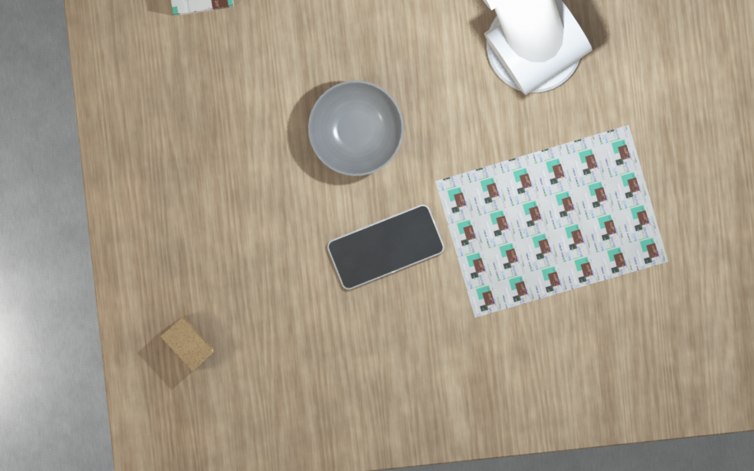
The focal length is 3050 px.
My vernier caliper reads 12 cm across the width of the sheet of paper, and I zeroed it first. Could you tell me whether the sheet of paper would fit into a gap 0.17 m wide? yes
